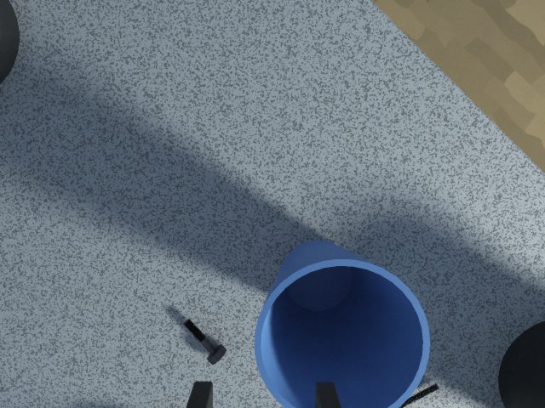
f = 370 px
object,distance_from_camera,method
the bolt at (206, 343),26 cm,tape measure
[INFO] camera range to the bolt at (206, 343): 26 cm
